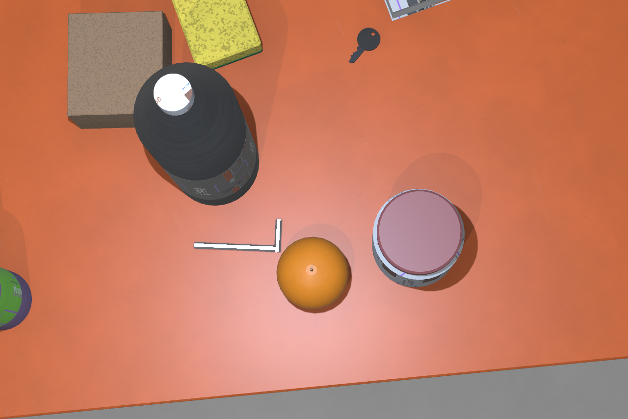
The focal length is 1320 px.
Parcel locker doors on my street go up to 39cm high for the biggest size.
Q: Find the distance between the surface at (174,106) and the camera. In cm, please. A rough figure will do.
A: approx. 102cm
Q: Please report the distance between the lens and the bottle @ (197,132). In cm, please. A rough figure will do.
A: approx. 107cm
